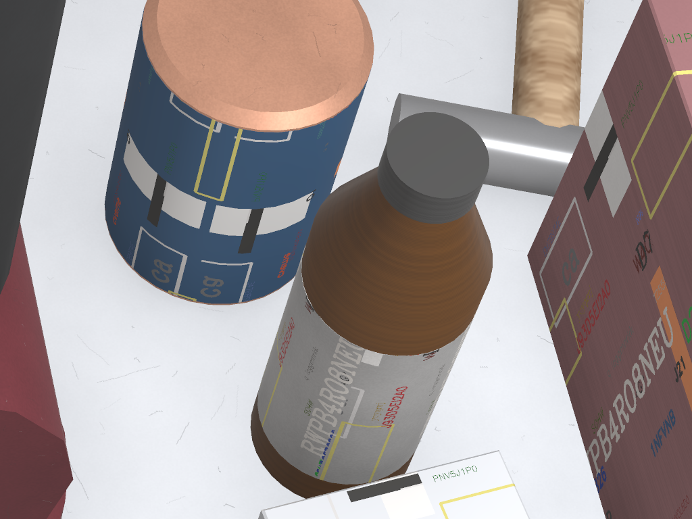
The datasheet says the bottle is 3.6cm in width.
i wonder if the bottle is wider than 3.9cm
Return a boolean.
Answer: False
